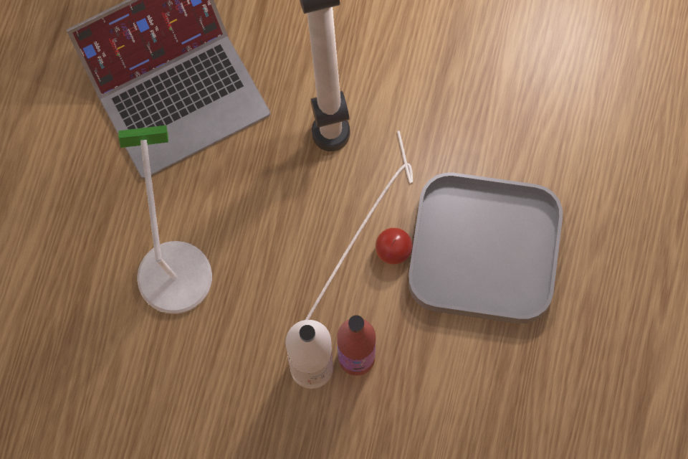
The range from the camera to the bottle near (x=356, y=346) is 3.3 meters.
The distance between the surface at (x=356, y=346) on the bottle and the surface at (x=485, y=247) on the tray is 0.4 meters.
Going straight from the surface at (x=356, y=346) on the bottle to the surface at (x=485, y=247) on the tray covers 0.4 meters.
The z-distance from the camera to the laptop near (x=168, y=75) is 3.4 meters.
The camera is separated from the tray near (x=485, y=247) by 3.3 meters.
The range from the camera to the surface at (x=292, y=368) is 3.2 meters.
